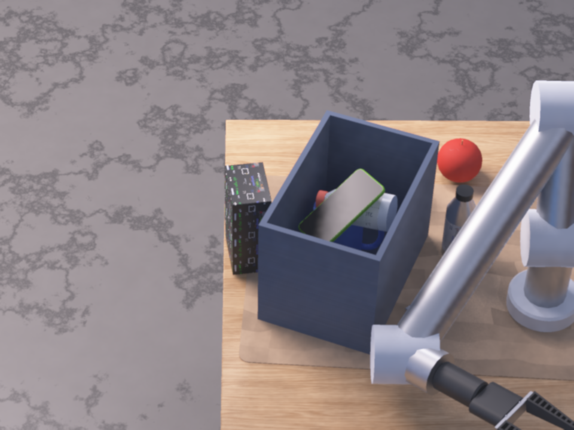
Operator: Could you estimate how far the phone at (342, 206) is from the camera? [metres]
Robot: 2.45
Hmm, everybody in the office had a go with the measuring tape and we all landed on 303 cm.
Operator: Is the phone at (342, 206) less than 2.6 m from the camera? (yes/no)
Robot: No
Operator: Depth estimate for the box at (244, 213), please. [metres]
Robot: 3.06
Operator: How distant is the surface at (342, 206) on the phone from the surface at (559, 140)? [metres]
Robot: 0.45
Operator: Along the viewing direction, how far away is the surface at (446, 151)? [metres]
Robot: 3.35
